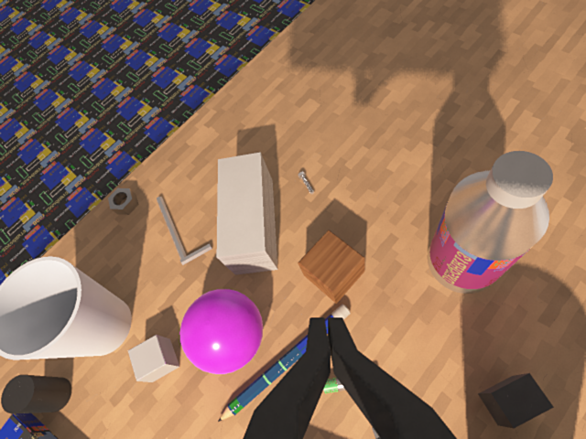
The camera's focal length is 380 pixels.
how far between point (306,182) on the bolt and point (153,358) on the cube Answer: approximately 215 millimeters
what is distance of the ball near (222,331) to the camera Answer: approximately 283 millimeters
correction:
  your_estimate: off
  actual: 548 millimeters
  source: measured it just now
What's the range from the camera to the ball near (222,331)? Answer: 548 millimeters
